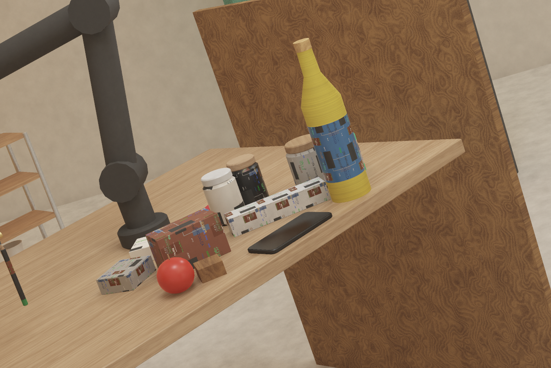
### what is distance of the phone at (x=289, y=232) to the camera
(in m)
2.21

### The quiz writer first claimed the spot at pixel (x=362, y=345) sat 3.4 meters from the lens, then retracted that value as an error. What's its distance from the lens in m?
3.11

